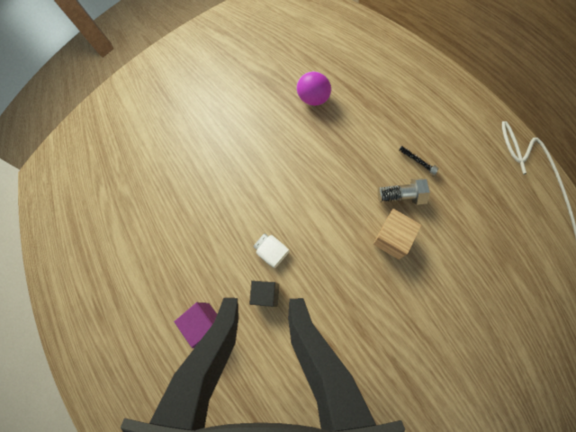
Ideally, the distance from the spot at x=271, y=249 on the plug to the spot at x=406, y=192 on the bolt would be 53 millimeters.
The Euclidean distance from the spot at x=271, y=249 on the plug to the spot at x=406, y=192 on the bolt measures 146 millimeters.
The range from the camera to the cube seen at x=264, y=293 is 244 millimeters.
